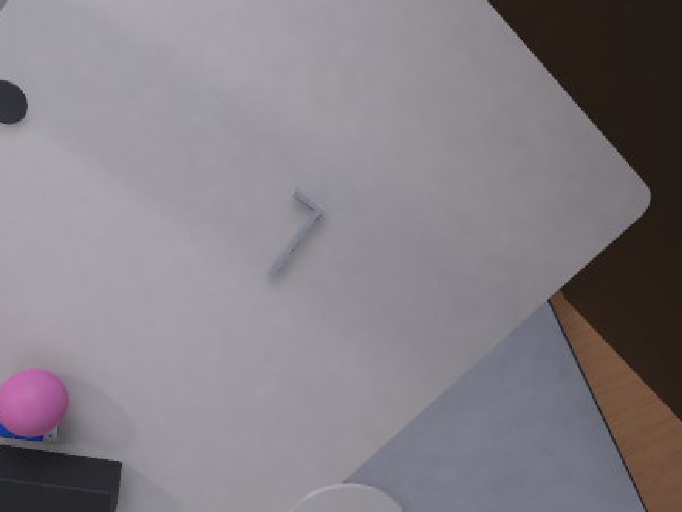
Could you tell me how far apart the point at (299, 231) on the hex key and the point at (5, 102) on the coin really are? 165 mm.
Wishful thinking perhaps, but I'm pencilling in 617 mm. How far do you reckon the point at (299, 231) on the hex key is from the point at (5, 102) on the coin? 165 mm.
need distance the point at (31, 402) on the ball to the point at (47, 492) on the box 68 mm.
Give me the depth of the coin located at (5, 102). 338 mm.
